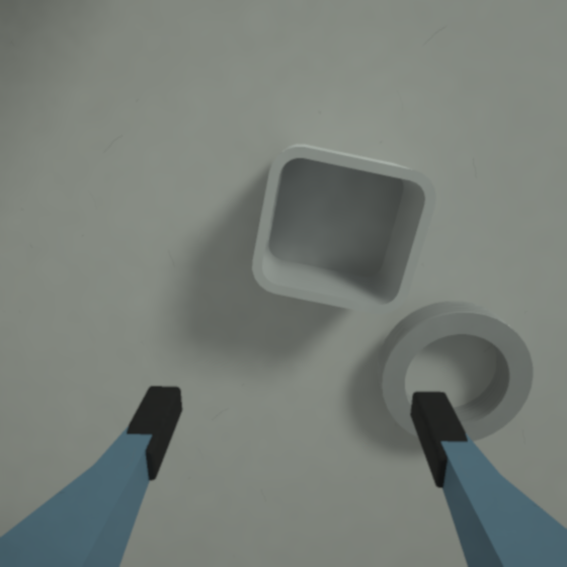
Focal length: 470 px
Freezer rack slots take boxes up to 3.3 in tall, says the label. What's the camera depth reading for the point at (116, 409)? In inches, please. 15.5
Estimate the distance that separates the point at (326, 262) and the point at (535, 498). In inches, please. 11
